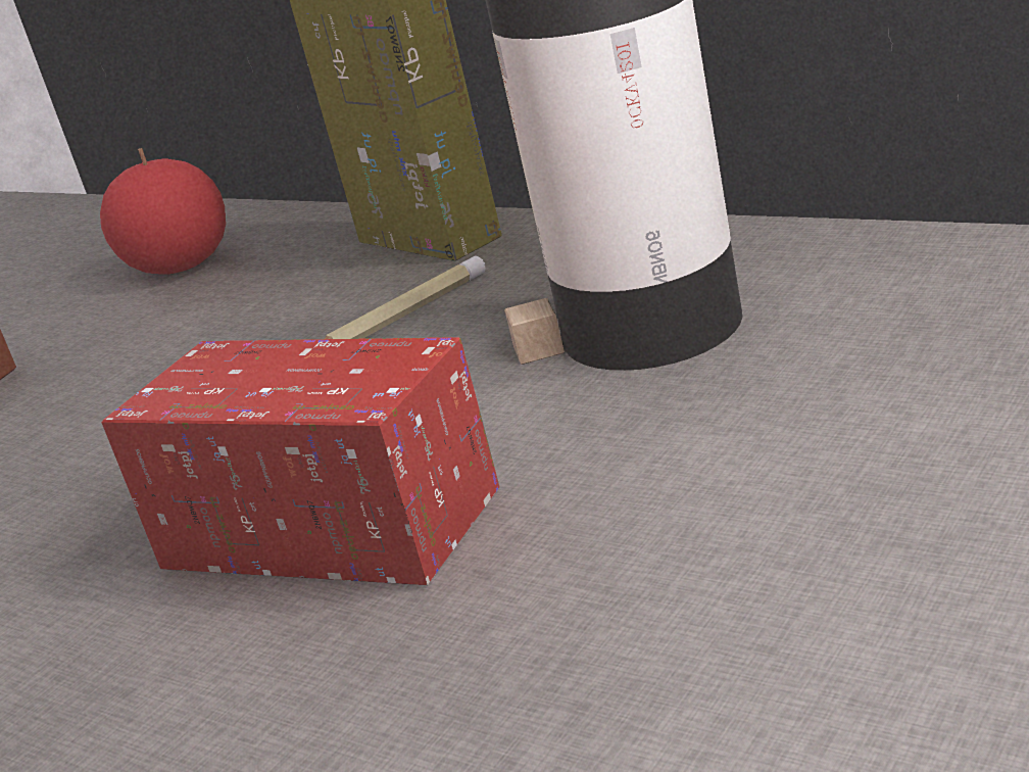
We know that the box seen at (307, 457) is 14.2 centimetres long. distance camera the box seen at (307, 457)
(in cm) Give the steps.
Actual span ≈ 14.2 cm (given)
Opposite edges: (118, 465), (492, 460)
Apparent span = sqrt((492 - 118)^2 + (465 - 460)^2) = 374 px
Focal length ≈ 1390 px
Depth = focal length * actual span / apparent span = 1390 * 14.2 / 374 = 52.8 cm
